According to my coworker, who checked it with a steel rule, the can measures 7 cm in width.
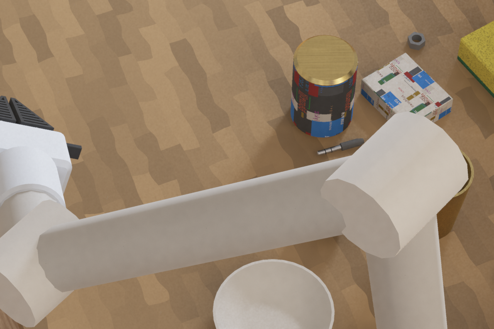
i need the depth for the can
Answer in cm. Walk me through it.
Actual span ≈ 7.0 cm (given)
Edge pixels: (292, 84), (355, 88)
Span in the image = √((355 - 292)² + (88 - 84)²) = 63 px
Focal length ≈ 1700 px
Depth = focal length × actual span / span in the image = 1700 × 7.0 / 63 = 188.9 cm
